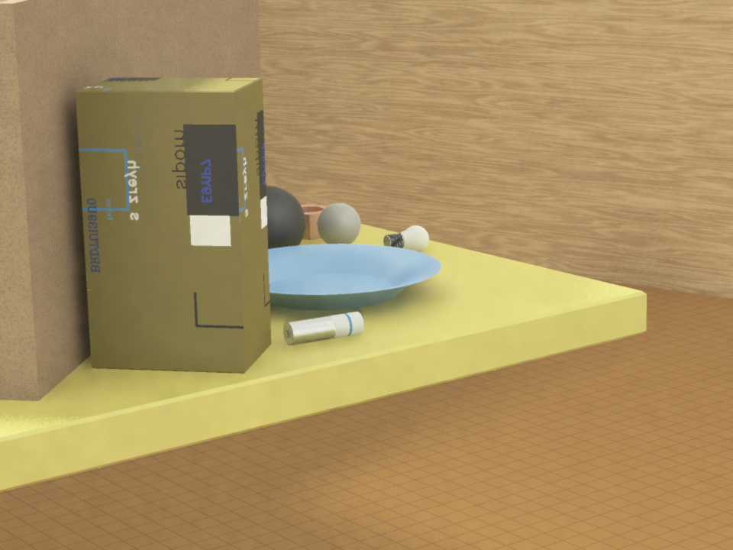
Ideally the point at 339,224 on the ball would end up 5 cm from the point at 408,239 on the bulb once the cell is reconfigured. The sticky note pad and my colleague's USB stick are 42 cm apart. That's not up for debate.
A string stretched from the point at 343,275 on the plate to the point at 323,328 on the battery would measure 16.6 cm.
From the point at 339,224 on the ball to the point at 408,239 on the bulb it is 5.6 cm.
